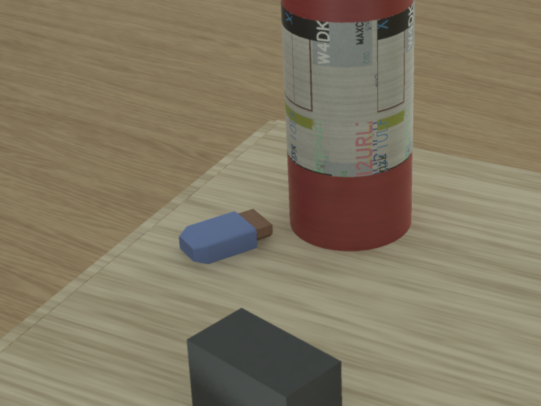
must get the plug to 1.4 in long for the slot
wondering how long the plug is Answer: 1.7 in.
